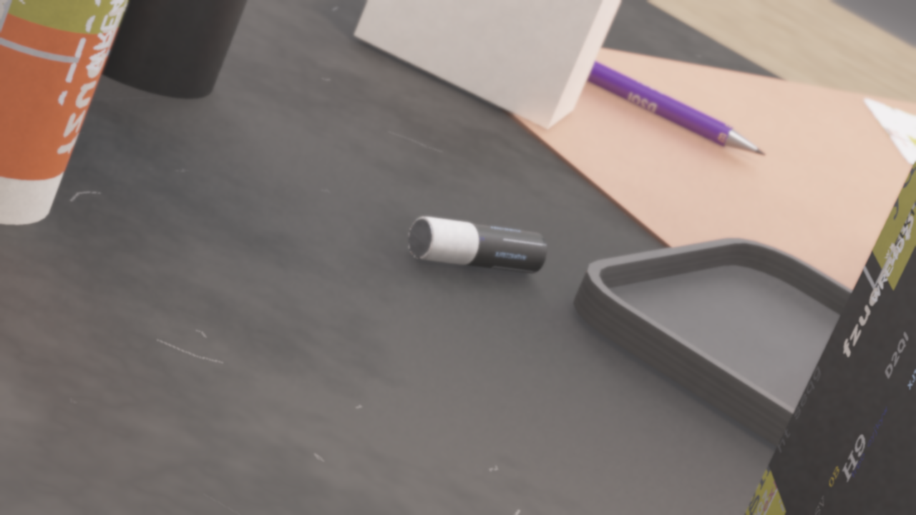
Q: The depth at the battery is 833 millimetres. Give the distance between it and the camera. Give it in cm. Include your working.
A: Distance = 83.3 cm (given)
There's nothing to calculate: the depth is 83.3 cm.
